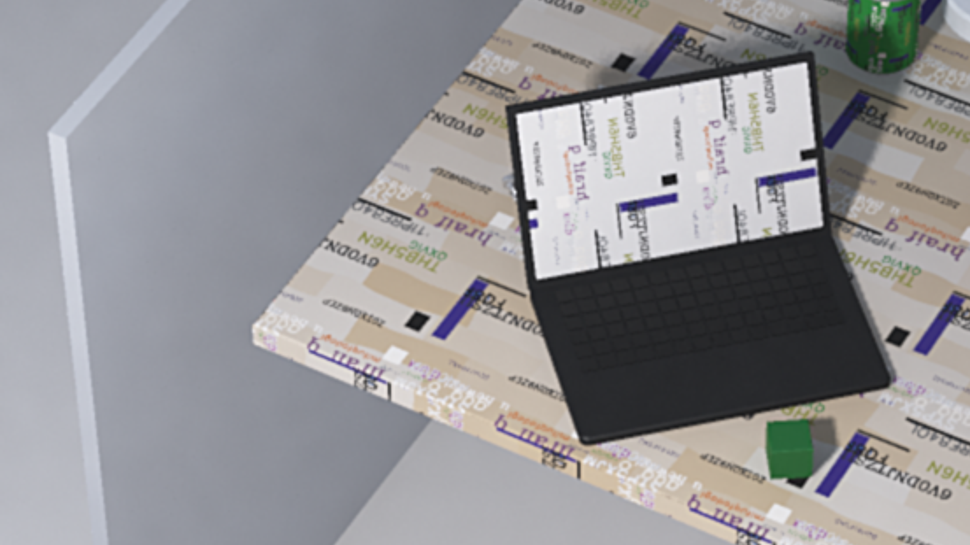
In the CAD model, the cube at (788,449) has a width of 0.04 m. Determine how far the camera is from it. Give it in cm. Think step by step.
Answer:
Physical span ~ 4.0 cm (from the question)
Endpoints: (765, 450), (812, 447)
Span in the image = sqrt((812 - 765)**2 + (450 - 447)**2) = 47 px
Focal length ~ 4870 px
Depth = focal length * physical span / span in the image = 4870 * 4.0 / 47 = 414.5 cm
